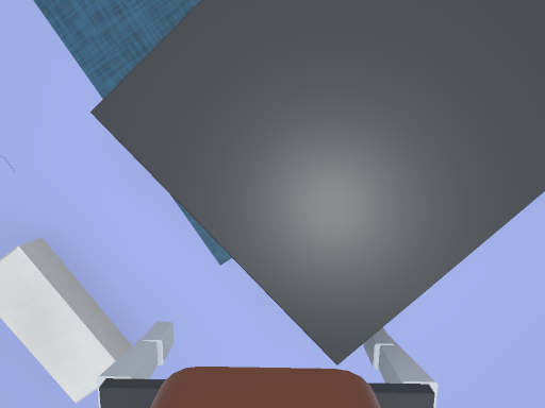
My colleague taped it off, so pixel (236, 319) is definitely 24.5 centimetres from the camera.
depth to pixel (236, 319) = 24.5 centimetres
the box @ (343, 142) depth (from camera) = 17.1 centimetres
